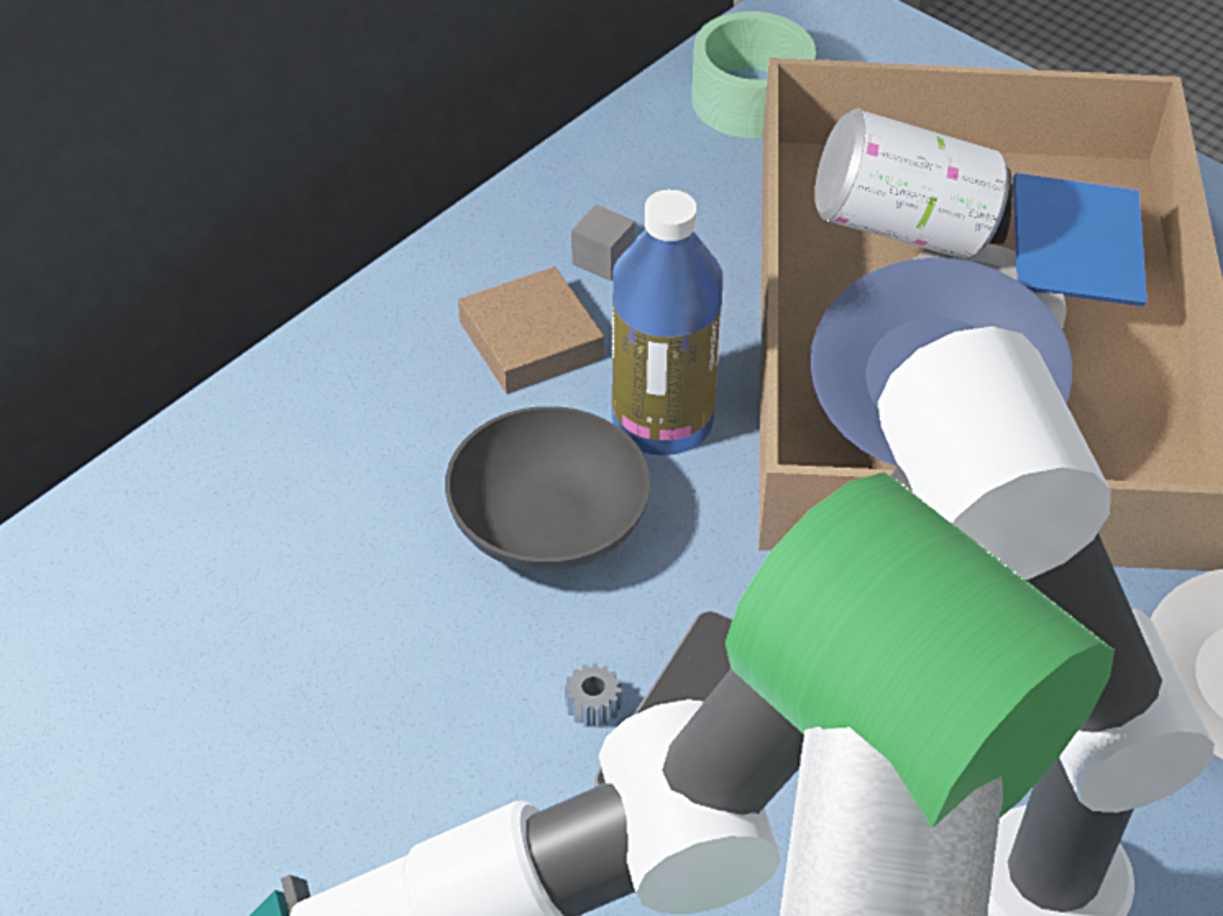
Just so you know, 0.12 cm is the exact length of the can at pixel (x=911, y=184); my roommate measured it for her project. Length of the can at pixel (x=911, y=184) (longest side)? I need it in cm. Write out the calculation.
0.12 cm can't be right, so I'll go by the picture.
Distance ≈ 123.9 cm
Opposite edges: (821, 159), (1002, 210)
Span in the image = √((1002 − 821)² + (210 − 159)²) = 188 px
Focal length ≈ 1890 px
Physical span = distance × span in the image ÷ focal length = 123.9 × 188 ÷ 1890 = 12.3 cm
